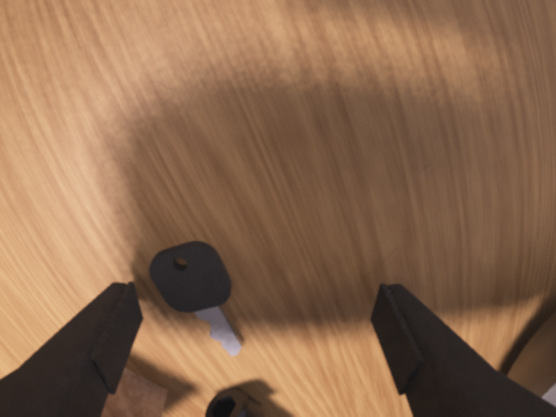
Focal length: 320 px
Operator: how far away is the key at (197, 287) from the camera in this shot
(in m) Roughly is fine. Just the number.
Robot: 0.08
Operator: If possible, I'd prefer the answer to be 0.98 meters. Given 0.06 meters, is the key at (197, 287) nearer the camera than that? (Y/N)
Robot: N
